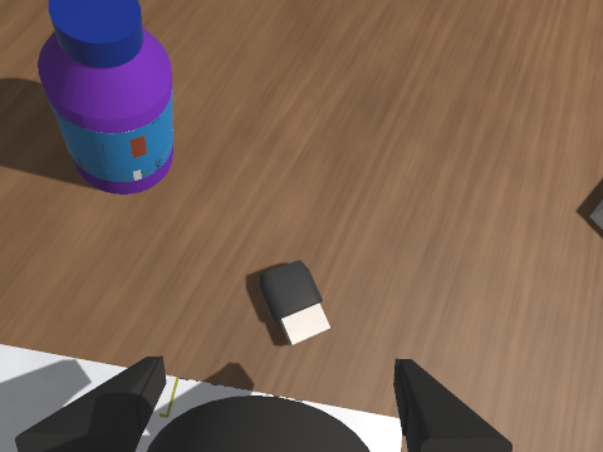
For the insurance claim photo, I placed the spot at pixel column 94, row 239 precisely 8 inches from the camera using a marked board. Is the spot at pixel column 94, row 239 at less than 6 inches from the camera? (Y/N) N
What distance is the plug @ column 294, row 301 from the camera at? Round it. 8 inches
